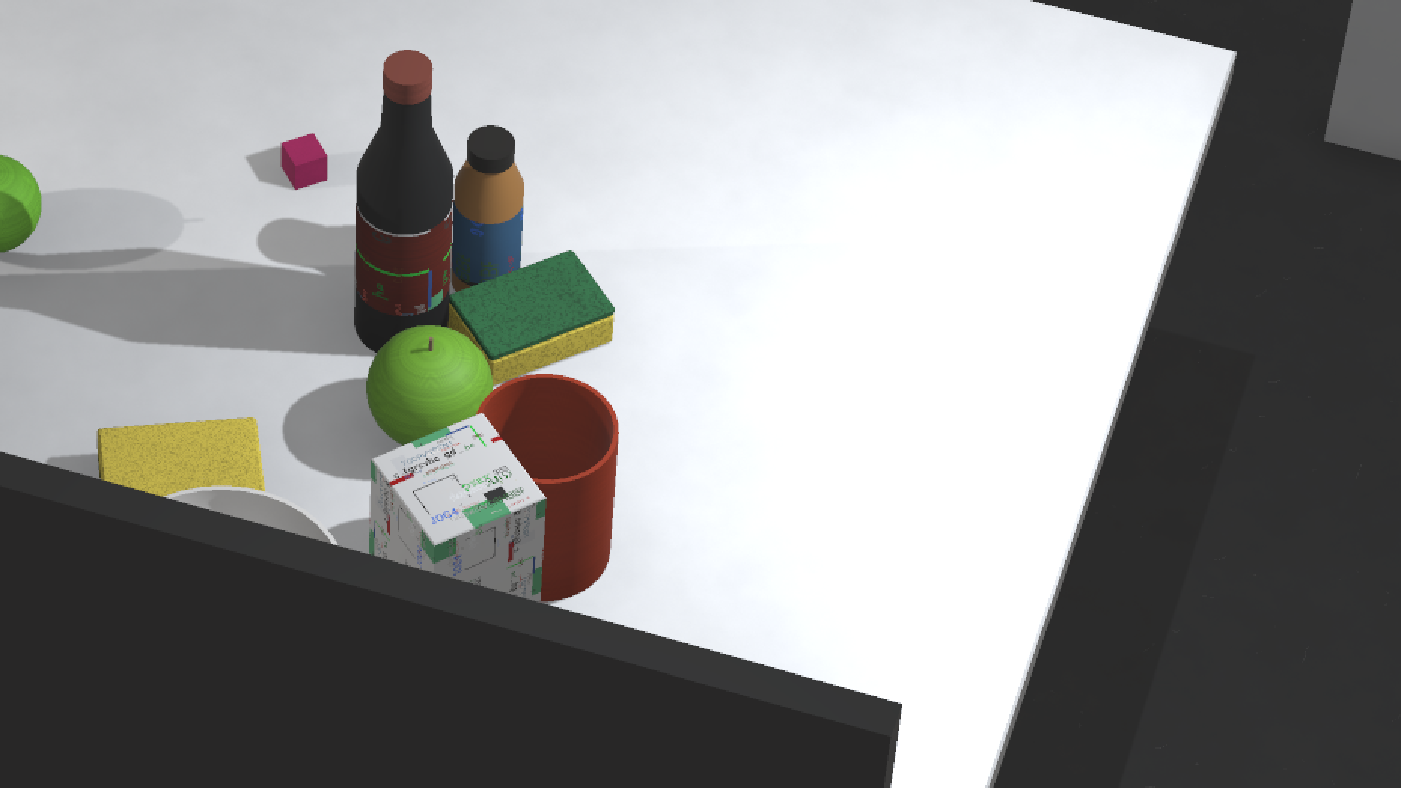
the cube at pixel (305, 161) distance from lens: 3.44 m
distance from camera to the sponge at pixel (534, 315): 3.34 m
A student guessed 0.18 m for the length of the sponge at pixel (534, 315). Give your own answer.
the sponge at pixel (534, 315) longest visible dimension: 0.09 m
